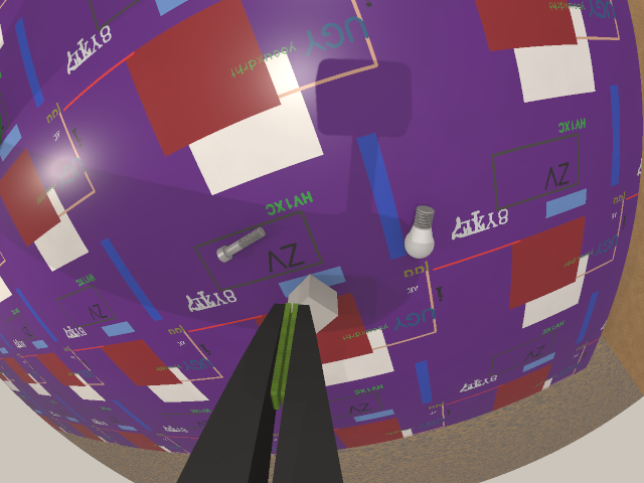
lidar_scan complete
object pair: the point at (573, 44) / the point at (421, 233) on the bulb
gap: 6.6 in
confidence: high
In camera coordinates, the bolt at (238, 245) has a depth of 7 in.
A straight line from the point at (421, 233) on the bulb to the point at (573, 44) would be 6.6 in long.
